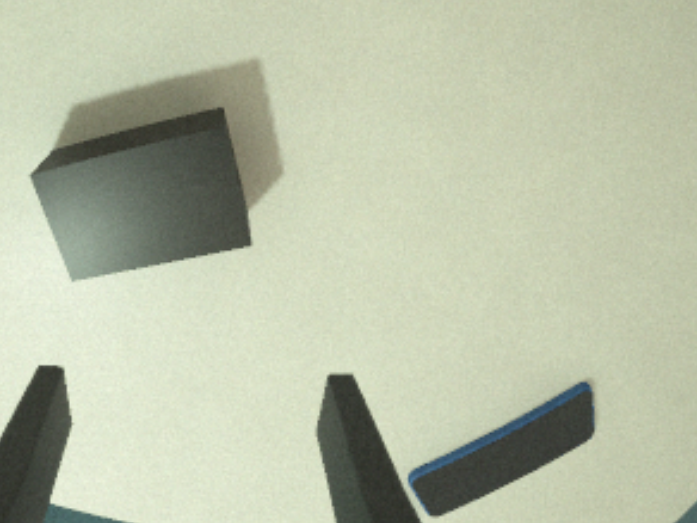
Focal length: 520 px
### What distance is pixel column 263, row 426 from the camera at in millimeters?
The camera is separated from pixel column 263, row 426 by 307 millimetres.

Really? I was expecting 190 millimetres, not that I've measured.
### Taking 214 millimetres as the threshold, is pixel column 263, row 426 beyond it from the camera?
Yes

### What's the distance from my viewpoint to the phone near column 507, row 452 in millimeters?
The scene depth at the phone near column 507, row 452 is 361 millimetres.

